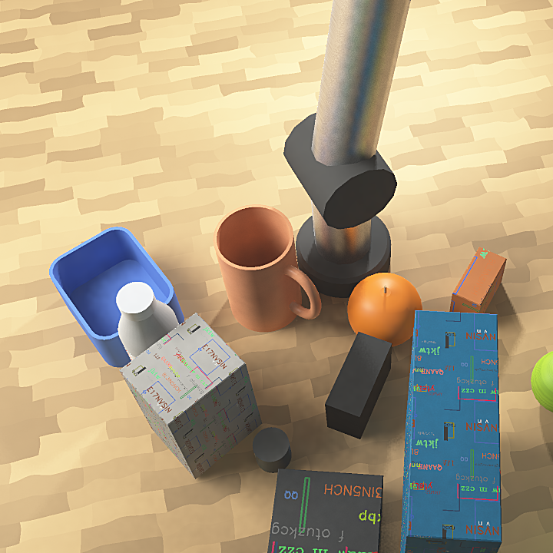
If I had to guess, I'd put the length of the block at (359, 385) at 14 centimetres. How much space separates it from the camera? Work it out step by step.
True span ≈ 9.1 cm
Opposite edges: (338, 430), (378, 339)
Span in the image = √((378 - 338)² + (430 - 339)²) = 99 px
Focal length ≈ 870 px
Distance = focal length × true span / span in the image = 870 × 9.1 / 99 = 80.0 cm
